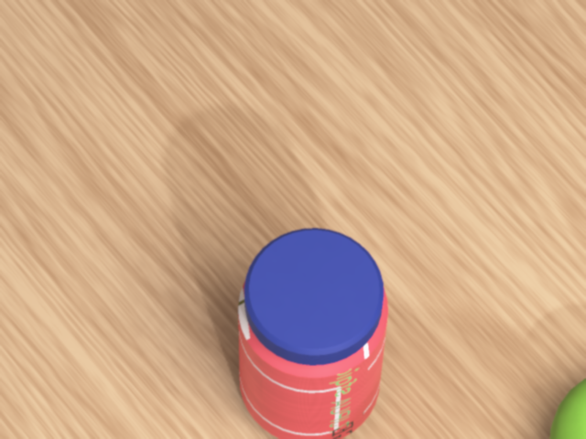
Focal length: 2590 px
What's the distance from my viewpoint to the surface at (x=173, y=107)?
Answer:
About 121.7 cm
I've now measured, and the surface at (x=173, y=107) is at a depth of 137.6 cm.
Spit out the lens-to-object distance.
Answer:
137.6 cm
